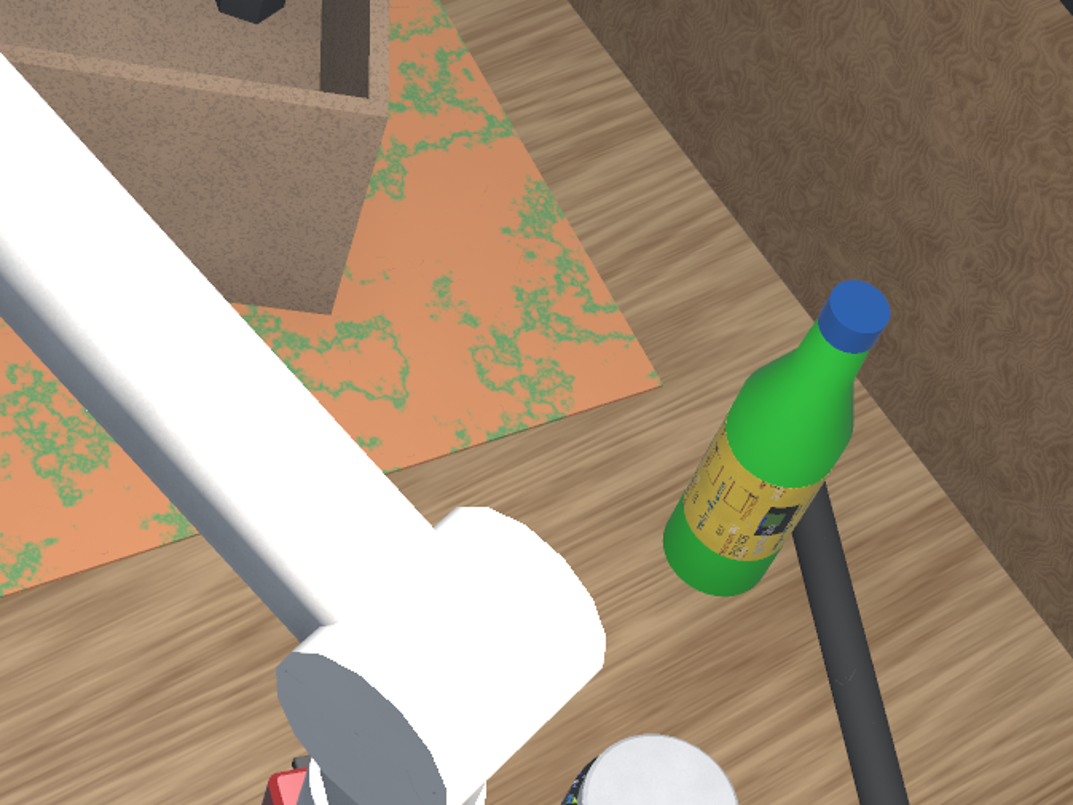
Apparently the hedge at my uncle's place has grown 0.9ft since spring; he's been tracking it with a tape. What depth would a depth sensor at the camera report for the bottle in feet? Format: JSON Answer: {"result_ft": 4.1}
